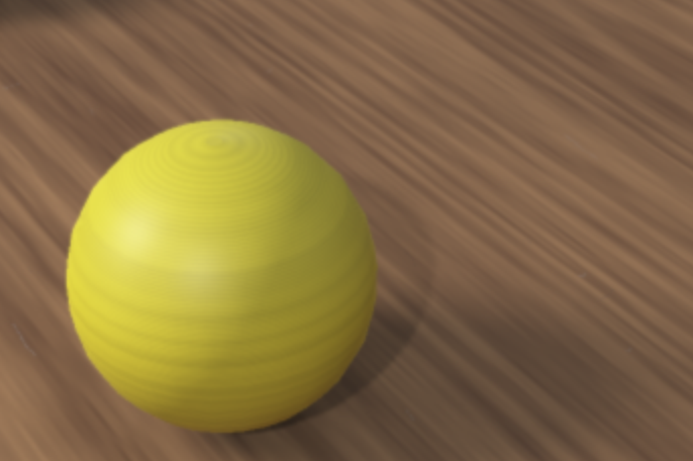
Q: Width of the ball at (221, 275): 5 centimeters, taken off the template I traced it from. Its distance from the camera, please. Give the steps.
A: Real span ≈ 5.0 cm (your figure)
Opposite edges: (113, 385), (330, 168)
Span in pixels = √((330 − 113)² + (385 − 168)²) = 307 px
Focal length ≈ 1700 px
Depth = focal length × real span ÷ span in pixels = 1700 × 5.0 ÷ 307 = 27.7 cm
